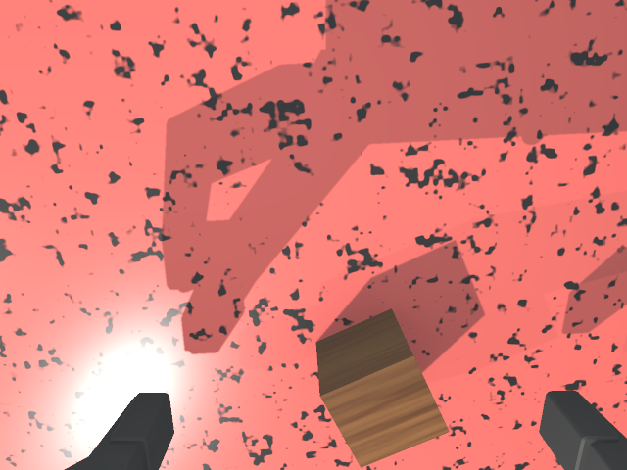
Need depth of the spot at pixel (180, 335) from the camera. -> 5 inches
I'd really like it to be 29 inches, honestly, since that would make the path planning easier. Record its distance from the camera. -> 5 inches
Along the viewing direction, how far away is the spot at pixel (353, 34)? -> 4.1 inches
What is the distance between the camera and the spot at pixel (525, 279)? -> 4.9 inches
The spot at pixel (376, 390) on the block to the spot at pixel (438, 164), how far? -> 2.4 inches
